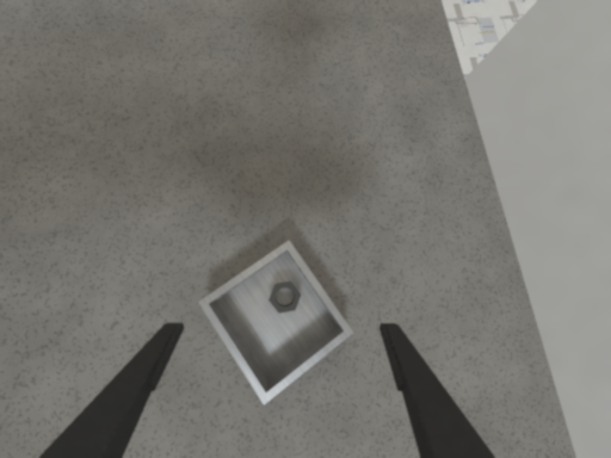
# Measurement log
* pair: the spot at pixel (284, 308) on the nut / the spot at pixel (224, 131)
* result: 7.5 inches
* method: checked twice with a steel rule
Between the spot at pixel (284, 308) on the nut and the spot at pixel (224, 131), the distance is 7.5 inches.
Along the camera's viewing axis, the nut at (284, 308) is 9.1 inches out.
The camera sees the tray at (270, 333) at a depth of 9.4 inches.
